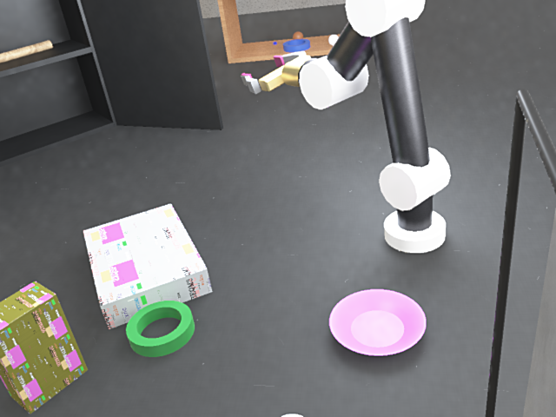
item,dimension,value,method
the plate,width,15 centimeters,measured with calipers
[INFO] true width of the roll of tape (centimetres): 10.9
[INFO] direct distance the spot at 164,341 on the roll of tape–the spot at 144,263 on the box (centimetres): 19.7
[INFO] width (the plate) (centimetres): 15
